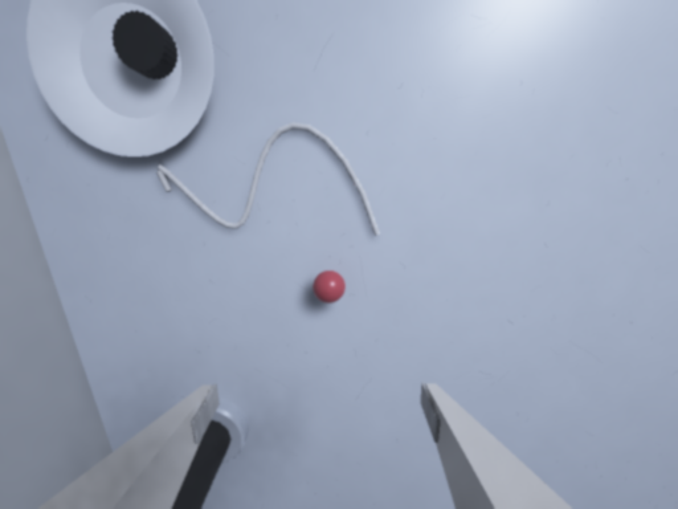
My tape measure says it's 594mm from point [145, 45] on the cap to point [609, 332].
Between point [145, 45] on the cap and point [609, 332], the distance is 594mm.
